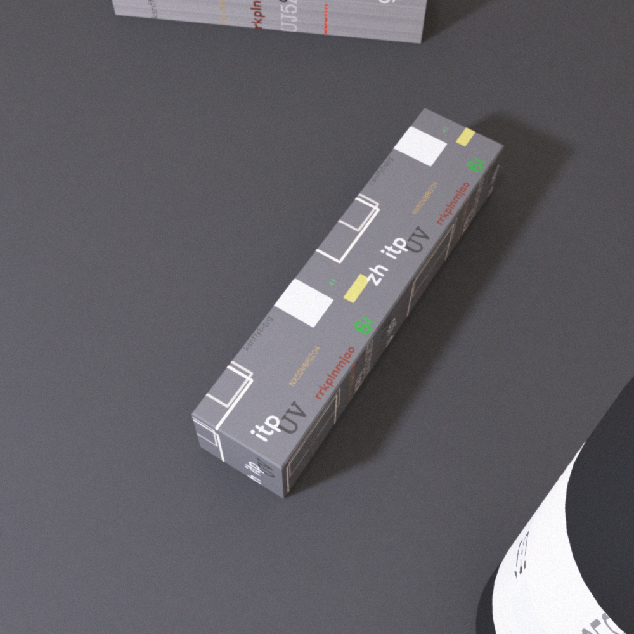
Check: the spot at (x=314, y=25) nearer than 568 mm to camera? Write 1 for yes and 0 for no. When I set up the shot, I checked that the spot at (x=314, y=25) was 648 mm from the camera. 0
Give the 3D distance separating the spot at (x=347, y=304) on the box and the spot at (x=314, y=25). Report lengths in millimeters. 248 mm
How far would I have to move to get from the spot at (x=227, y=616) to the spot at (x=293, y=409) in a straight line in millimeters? 107 mm
